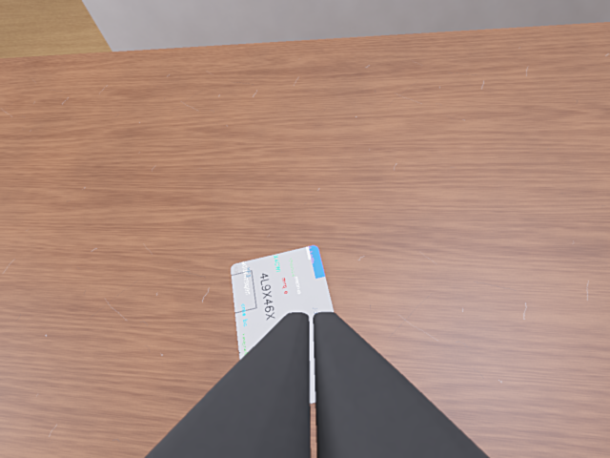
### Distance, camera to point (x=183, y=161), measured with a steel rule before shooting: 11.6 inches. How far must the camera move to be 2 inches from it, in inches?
Going by the figure you gave, it's 9.6 inches.

